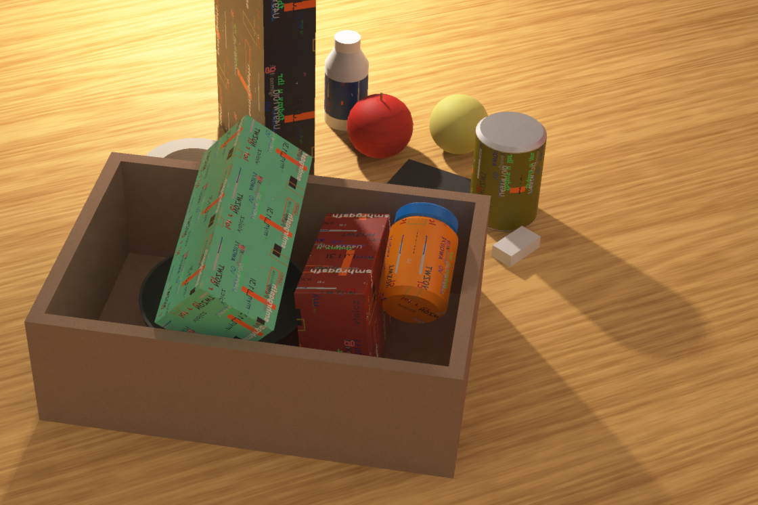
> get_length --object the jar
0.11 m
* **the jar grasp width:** 0.06 m.
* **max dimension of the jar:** 0.11 m.
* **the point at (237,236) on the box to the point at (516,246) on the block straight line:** 0.37 m.
